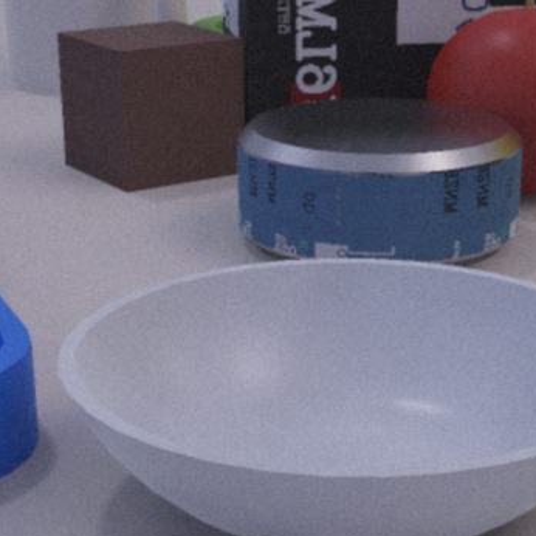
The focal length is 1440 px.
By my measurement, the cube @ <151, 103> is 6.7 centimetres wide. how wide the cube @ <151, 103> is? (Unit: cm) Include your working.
True size ~ 6.7 cm (as stated)
So the width is 6.7 cm.
